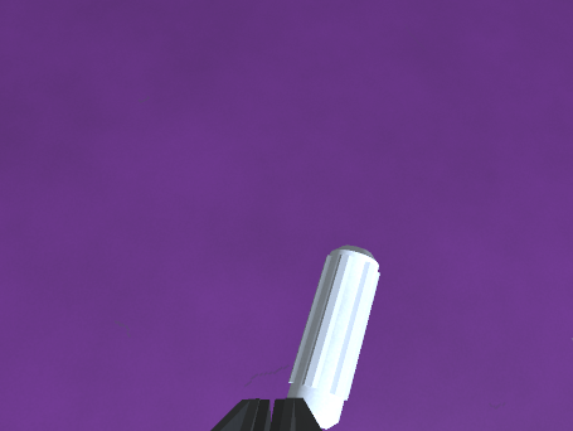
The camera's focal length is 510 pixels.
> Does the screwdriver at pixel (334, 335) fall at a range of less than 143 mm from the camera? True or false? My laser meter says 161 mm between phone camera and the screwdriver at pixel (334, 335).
False.
